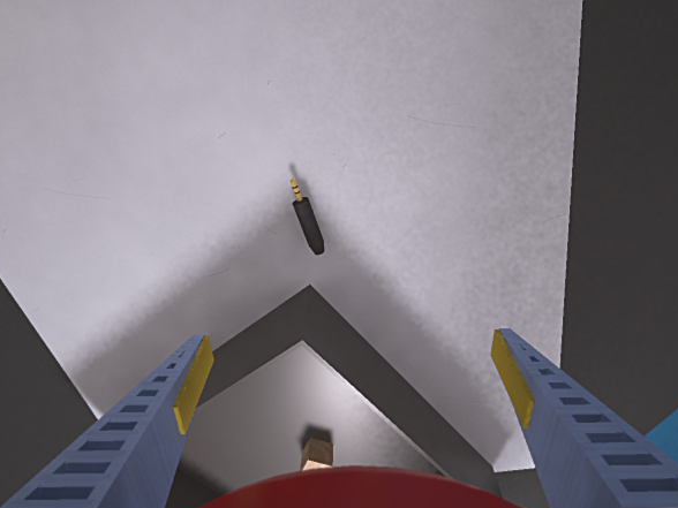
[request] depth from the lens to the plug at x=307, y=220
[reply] 26.1cm
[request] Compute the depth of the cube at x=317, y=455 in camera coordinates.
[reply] 35.5cm
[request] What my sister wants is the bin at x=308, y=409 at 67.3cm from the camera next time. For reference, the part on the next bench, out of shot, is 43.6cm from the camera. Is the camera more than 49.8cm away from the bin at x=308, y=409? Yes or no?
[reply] no
